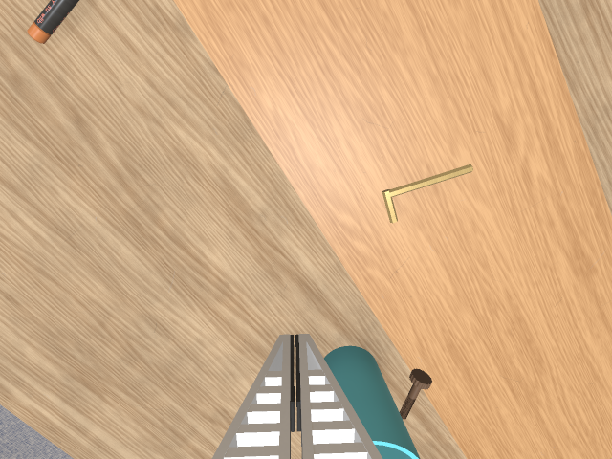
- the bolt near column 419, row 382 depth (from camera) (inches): 11.9
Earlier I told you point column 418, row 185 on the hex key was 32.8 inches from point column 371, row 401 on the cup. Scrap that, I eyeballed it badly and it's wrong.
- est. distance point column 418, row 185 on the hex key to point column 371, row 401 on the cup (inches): 6.3
